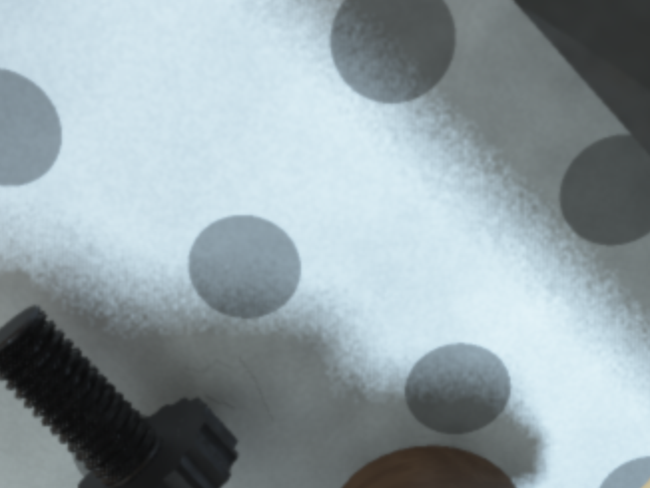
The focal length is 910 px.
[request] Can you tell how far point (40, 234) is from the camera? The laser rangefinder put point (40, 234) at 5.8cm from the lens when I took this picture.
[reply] 5.8cm.
